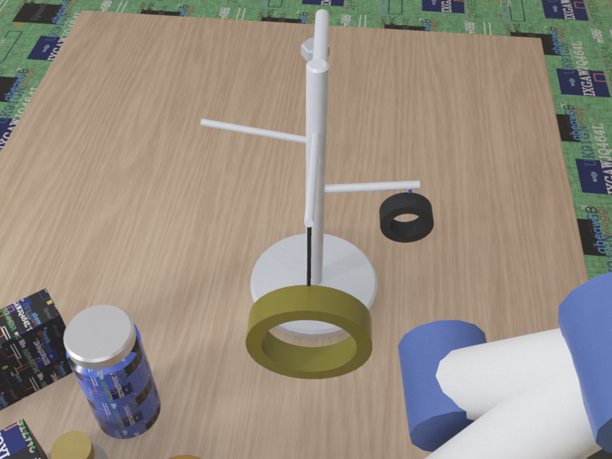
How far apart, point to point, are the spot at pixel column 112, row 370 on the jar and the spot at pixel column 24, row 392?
It comes to 16.6 cm.
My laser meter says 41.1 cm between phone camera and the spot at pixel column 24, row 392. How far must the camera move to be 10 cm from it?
Going by the figure you gave, it's 31.1 cm.
